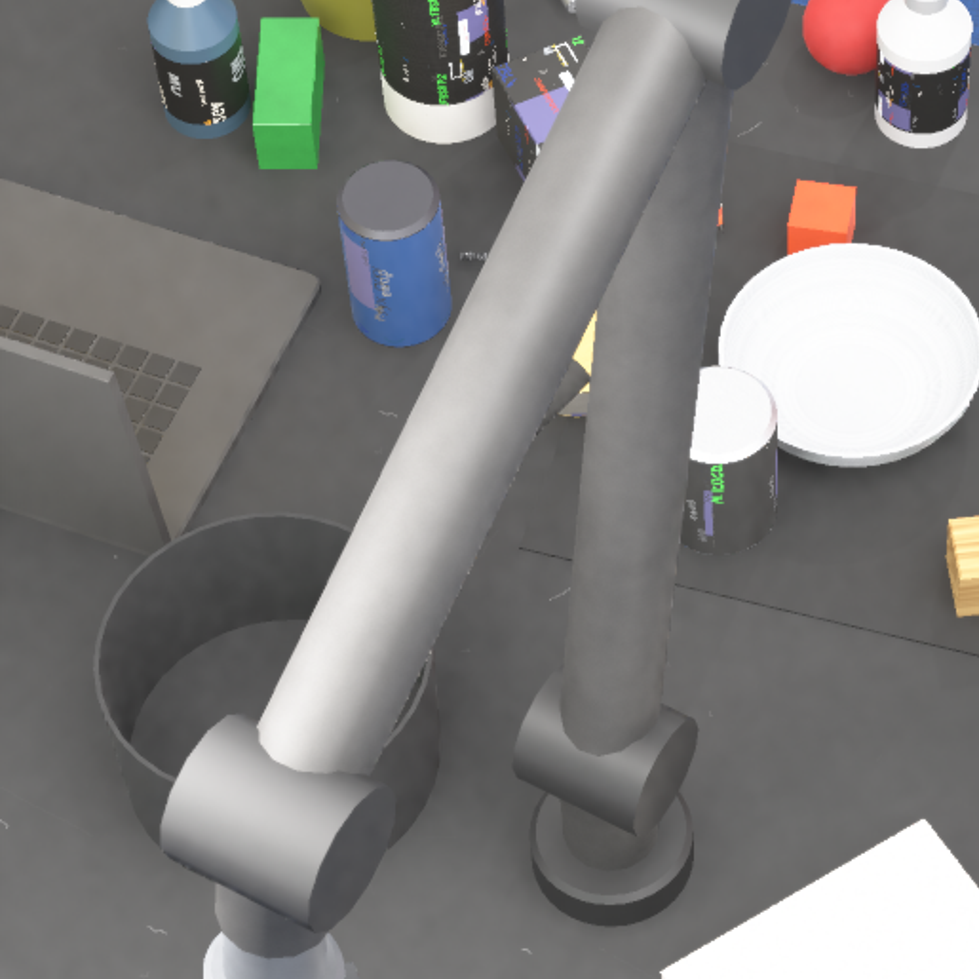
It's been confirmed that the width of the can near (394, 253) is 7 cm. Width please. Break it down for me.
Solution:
Real size = 7.0 cm (as stated)
There's nothing to calculate: the width is 7.0 cm.
